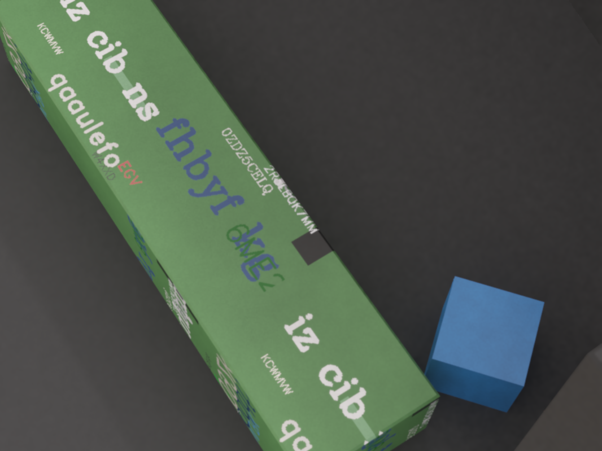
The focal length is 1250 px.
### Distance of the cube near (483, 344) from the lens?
It's about 15.3 inches away.

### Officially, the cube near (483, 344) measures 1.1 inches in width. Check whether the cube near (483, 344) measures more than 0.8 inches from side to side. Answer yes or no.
yes

